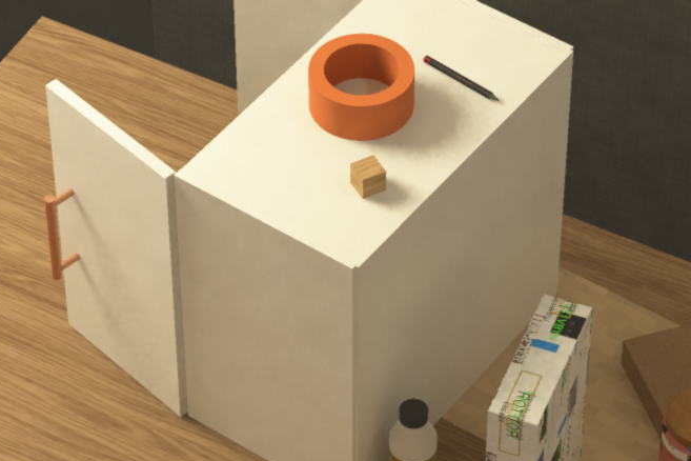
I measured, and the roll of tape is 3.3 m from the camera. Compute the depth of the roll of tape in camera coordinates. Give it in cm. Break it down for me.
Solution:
Depth = 330.0 cm (given)
So the depth is 330.0 cm.
